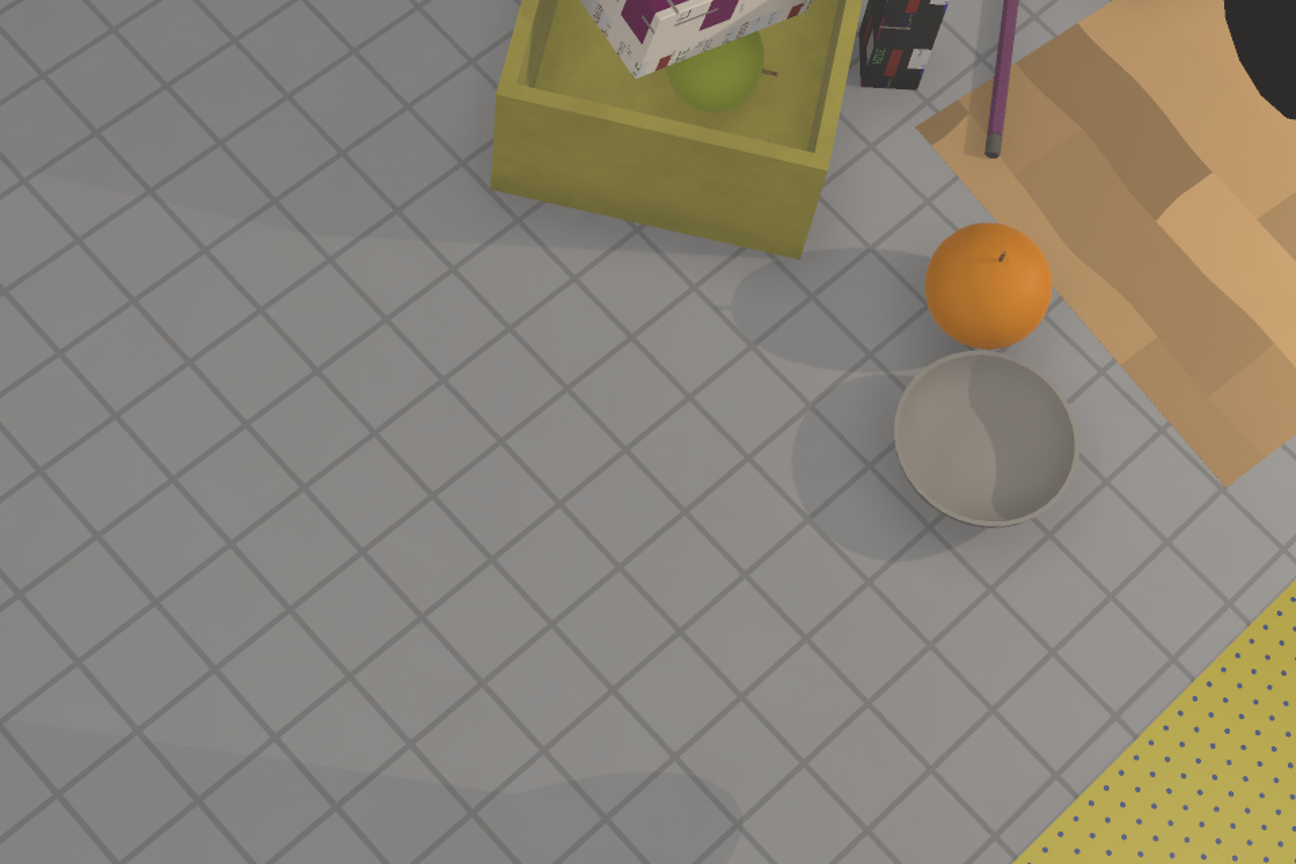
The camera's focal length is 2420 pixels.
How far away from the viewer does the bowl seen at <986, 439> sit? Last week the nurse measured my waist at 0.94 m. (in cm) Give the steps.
Real span: about 11.3 cm
Opposite edges: (895, 439), (1078, 439)
Apparent span = 1078 - 895 = 183 px
Depth = focal length * real span / apparent span = 2420 * 11.3 / 183 = 149.4 cm
